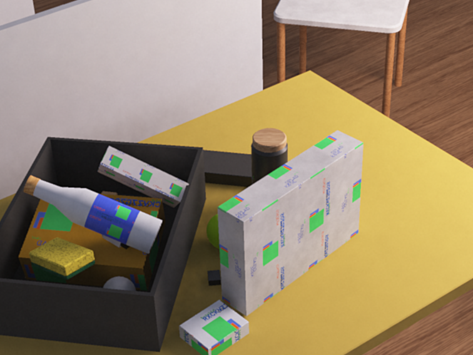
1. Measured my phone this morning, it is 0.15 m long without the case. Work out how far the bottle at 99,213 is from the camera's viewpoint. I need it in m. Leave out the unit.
1.6
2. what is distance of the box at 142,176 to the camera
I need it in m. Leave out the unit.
1.7
